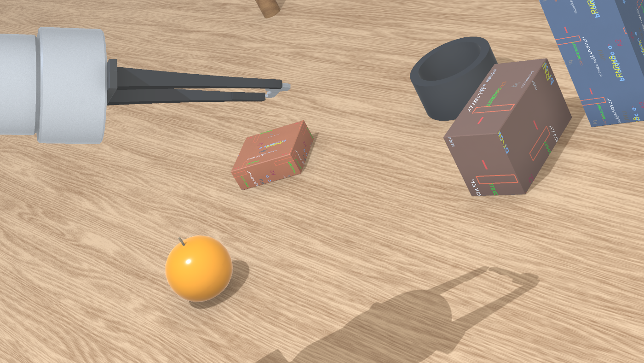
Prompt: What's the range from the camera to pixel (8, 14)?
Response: I'd estimate 103 inches.

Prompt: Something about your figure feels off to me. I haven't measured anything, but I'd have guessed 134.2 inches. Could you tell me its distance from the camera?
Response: Somewhere near 103 inches.

